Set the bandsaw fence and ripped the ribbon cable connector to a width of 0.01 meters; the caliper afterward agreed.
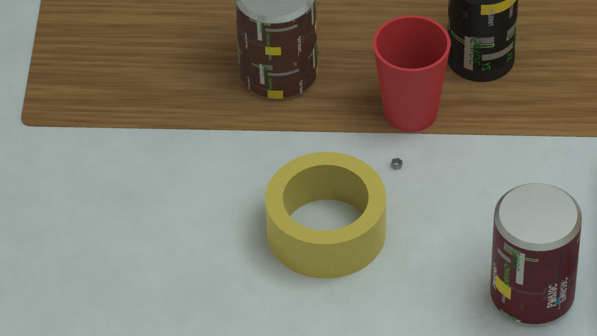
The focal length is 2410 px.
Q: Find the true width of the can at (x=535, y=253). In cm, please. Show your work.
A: Distance from the camera ≈ 204.4 cm
Edge pixels: (492, 251), (578, 256)
Span in pixels = √((578 - 492)² + (256 - 251)²) = 86 px
True span = distance from the camera · span in pixels / focal length = 204.4 · 86 / 2410 = 7.3 cm
